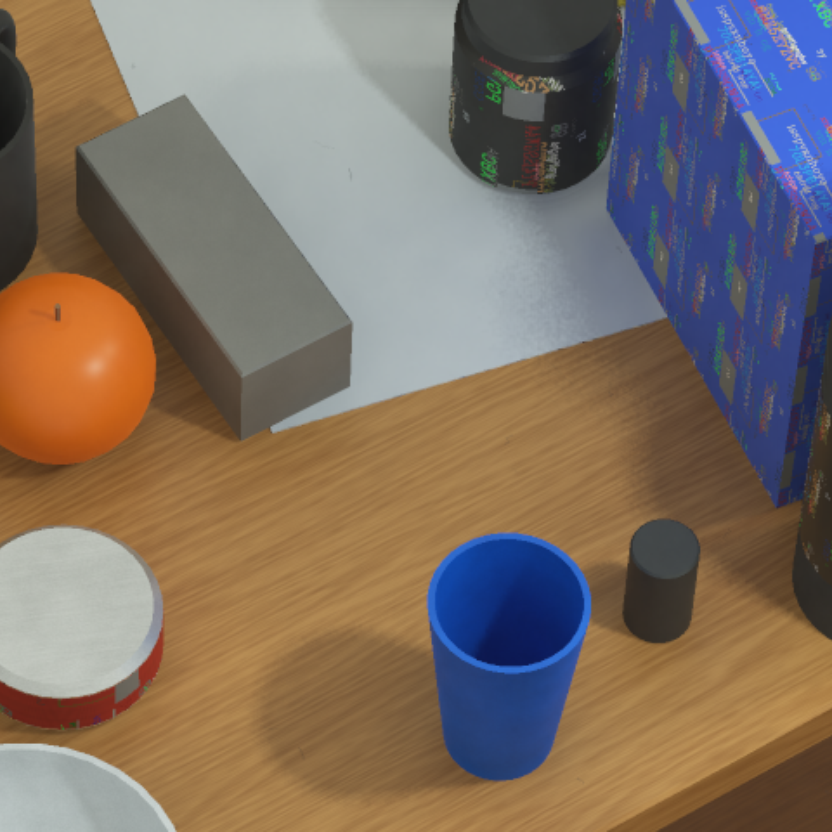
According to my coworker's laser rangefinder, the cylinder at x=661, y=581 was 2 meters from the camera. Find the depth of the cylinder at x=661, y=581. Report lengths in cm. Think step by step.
Depth = 200.0 cm (as stated)
So the depth is 200.0 cm.
